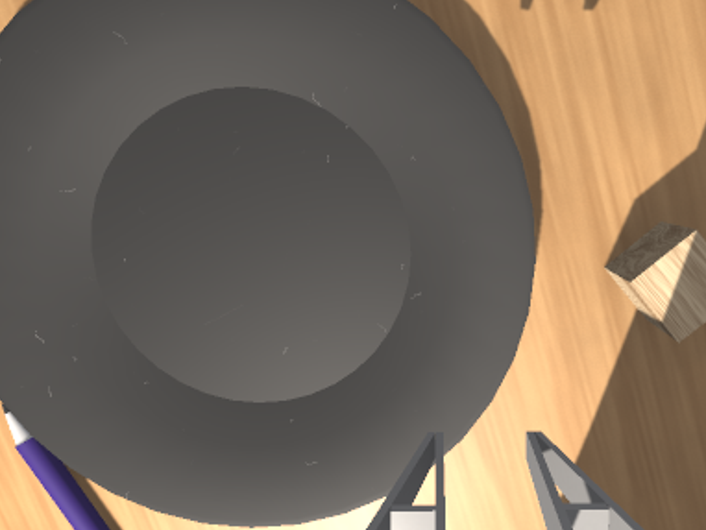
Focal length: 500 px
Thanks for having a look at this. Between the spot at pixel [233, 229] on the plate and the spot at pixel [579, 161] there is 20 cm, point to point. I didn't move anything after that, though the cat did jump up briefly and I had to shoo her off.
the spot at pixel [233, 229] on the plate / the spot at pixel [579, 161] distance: 20 cm
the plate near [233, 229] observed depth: 30.3 cm
